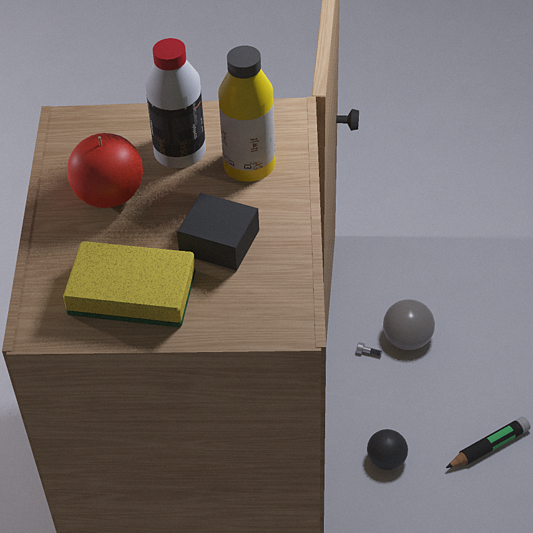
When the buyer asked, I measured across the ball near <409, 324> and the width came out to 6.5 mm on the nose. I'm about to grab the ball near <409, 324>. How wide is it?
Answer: It looks closer to 6.5 centimeters, so I'd double-check that 6.5 mm.
